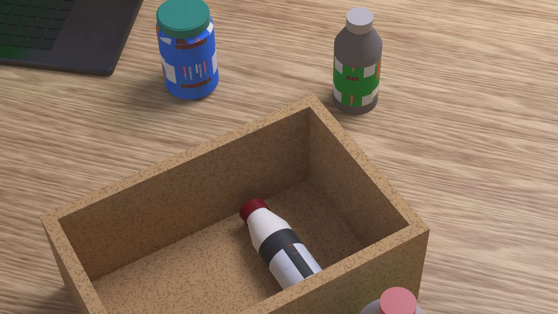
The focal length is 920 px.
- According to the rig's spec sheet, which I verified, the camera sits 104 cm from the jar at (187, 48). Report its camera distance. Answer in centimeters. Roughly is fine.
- 104 cm
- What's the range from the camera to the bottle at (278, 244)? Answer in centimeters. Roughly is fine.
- ~92 cm
